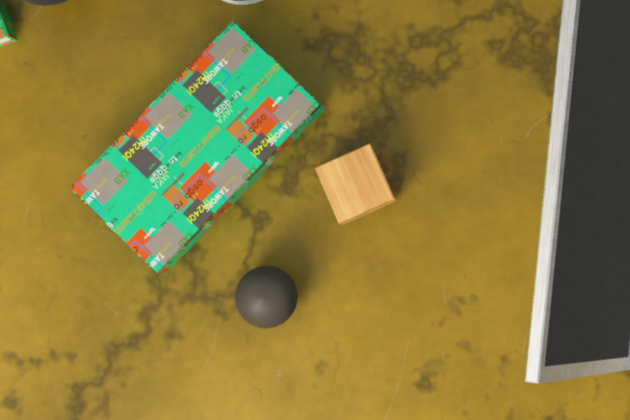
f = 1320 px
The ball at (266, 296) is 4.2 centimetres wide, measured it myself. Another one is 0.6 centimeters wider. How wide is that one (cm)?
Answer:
4.8 centimeters
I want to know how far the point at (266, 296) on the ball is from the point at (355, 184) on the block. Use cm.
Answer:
around 9.6 centimeters
